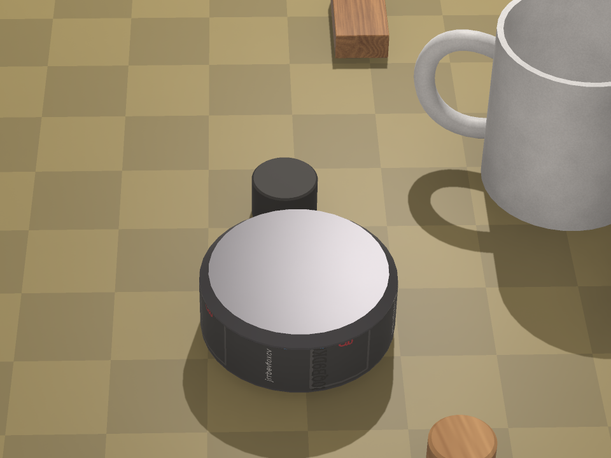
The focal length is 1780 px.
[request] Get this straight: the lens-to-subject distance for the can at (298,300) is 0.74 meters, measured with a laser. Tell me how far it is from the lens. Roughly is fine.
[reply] 0.74 meters
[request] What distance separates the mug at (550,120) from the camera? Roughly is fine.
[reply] About 0.79 meters
